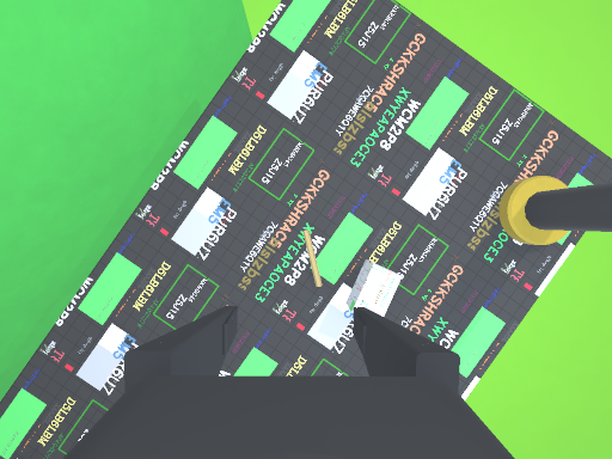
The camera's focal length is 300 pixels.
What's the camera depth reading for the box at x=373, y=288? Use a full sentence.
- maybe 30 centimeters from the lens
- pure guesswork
In camera coordinates, the box at x=373, y=288 has a depth of 35.4 centimeters.
